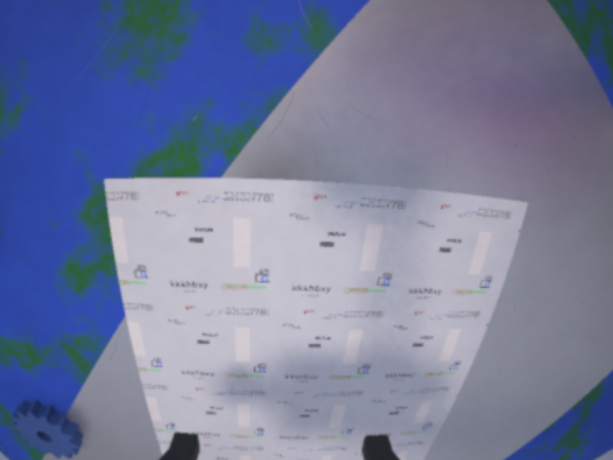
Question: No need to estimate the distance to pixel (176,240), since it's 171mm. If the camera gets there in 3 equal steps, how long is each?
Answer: 57mm

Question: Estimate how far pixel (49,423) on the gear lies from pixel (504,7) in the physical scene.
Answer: 371mm

